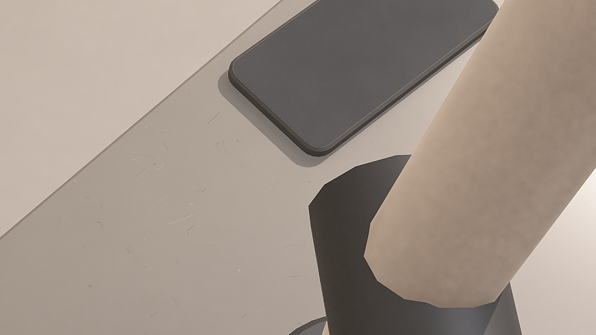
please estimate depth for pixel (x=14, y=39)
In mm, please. 1922 millimetres
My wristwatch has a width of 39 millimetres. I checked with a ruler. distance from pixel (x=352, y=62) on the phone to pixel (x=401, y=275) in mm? 291 millimetres
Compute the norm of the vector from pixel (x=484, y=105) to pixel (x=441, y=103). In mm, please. 361 millimetres
